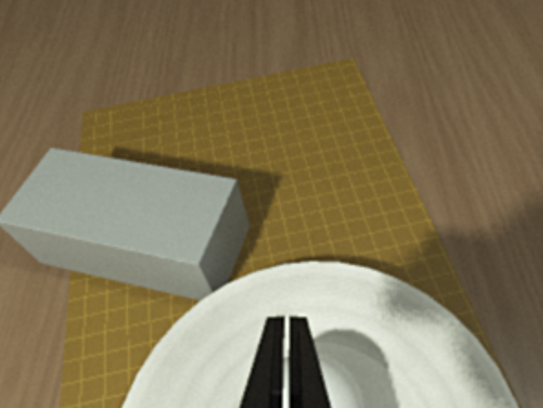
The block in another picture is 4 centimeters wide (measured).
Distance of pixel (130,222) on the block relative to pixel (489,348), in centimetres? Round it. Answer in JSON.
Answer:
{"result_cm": 20}
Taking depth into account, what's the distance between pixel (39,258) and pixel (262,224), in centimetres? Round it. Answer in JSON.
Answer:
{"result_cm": 14}
